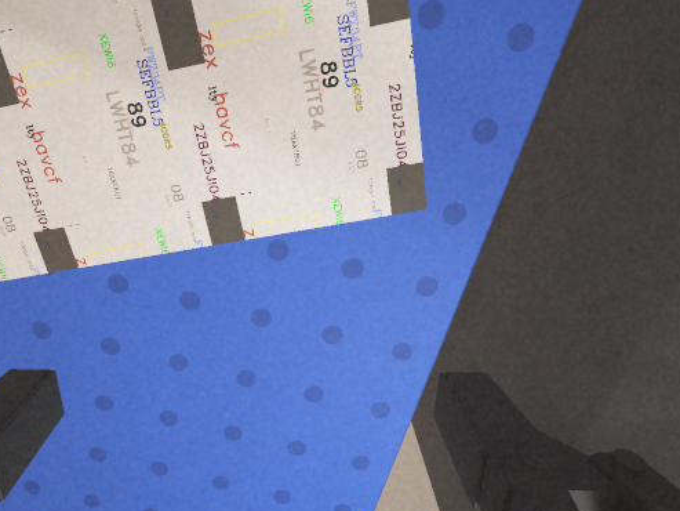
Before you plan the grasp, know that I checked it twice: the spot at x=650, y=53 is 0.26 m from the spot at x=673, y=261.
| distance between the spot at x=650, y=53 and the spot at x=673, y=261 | 0.26 m |
